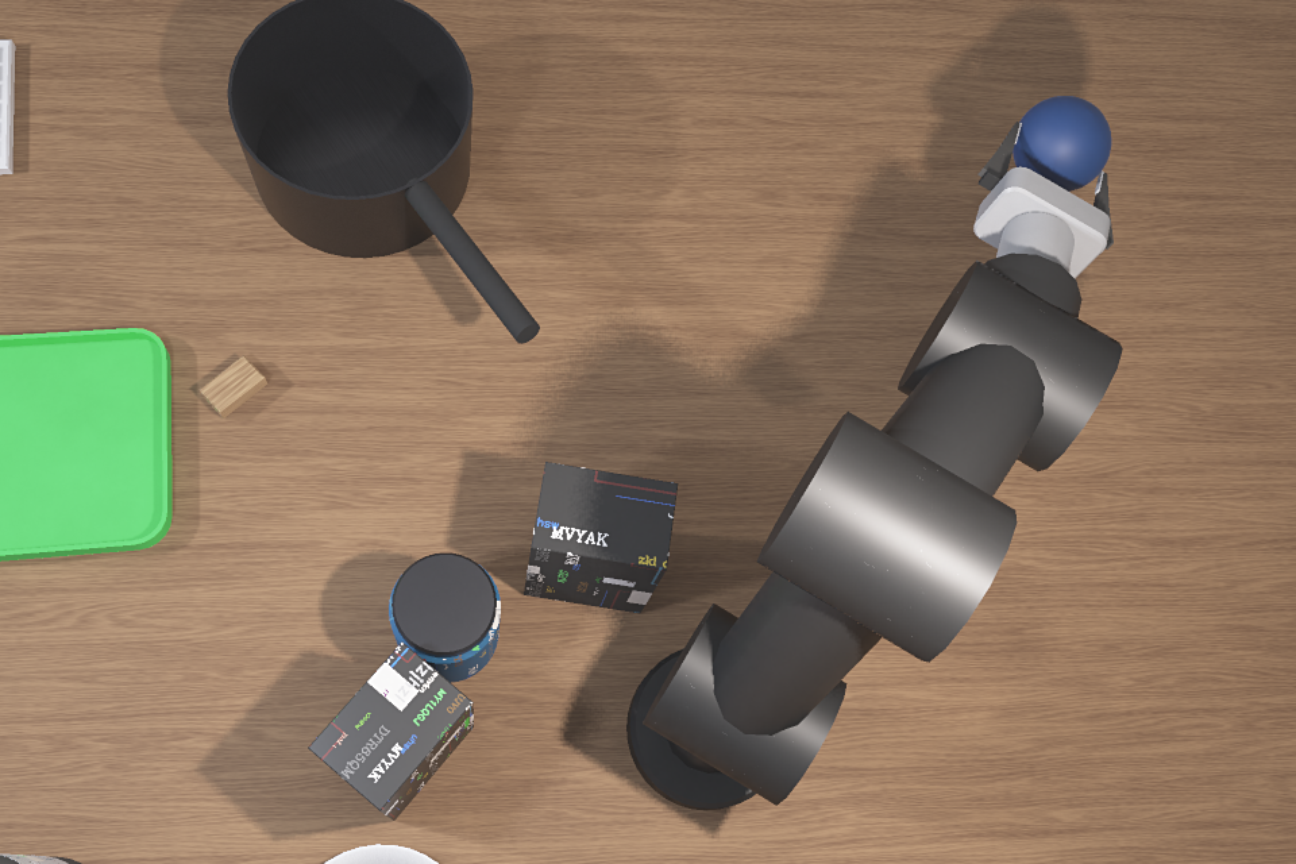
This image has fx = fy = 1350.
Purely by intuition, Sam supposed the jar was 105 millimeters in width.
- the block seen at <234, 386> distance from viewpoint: 1130 millimeters
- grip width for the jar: 88 millimeters
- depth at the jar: 982 millimeters
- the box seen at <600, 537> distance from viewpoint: 970 millimeters
